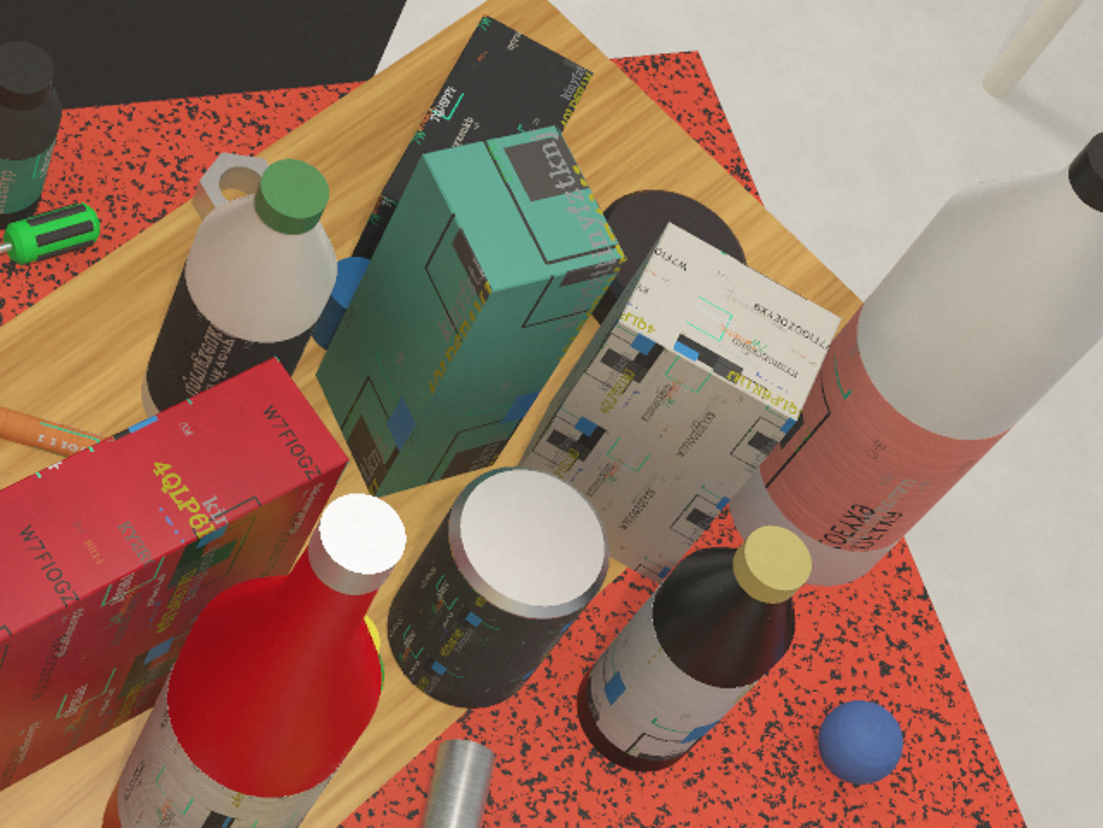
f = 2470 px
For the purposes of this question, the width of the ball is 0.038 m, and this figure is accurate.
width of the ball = 0.038 m
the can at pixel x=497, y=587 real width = 0.071 m
